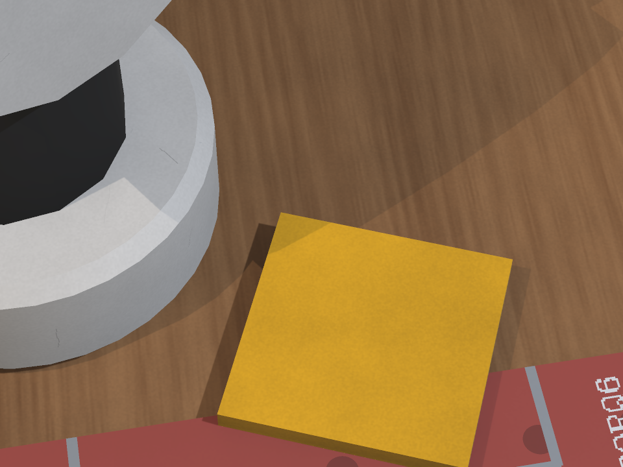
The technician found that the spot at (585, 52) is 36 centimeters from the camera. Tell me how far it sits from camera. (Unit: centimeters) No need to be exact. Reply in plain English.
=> Relative to the camera, the spot at (585, 52) sits at a depth of 36 centimeters.
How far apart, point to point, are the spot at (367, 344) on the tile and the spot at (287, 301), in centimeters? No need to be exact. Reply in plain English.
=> From the spot at (367, 344) on the tile to the spot at (287, 301) it is 2 centimeters.
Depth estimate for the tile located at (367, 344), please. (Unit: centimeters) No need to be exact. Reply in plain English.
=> The range from the camera to the tile located at (367, 344) is 31 centimeters.
